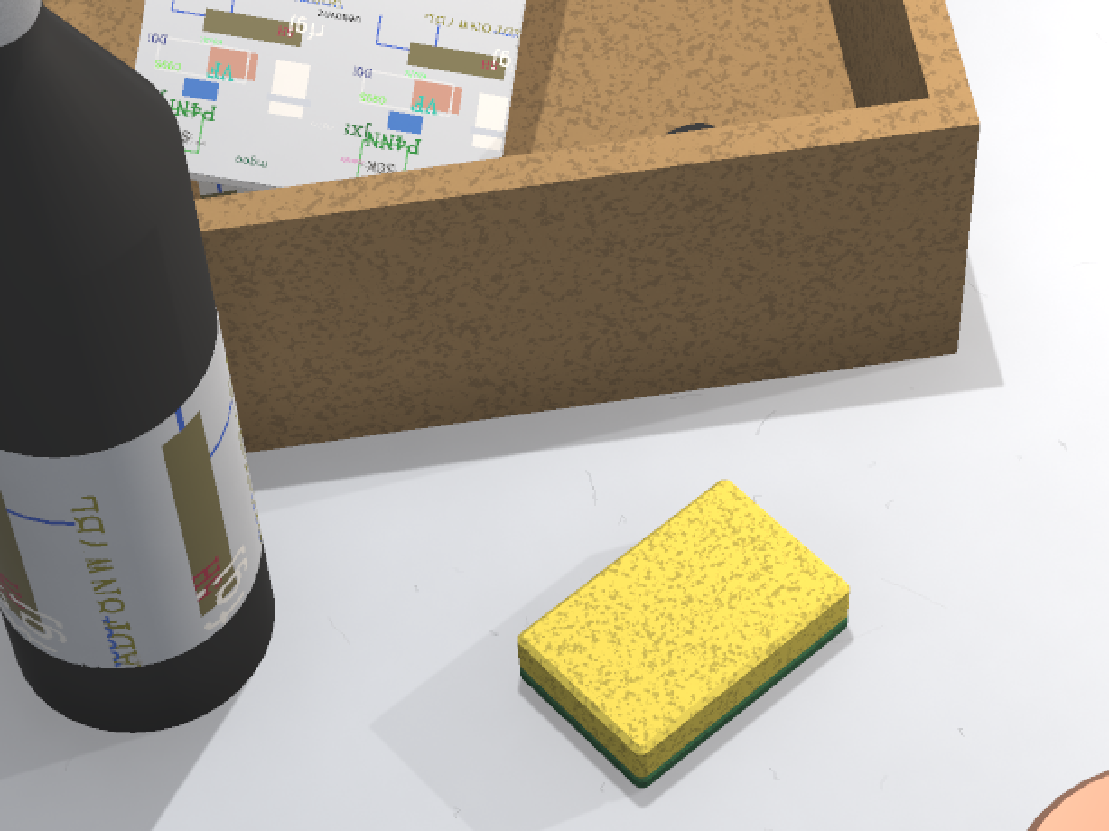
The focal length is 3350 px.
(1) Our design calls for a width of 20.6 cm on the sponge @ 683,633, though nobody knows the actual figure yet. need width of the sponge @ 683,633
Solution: 6.4 cm
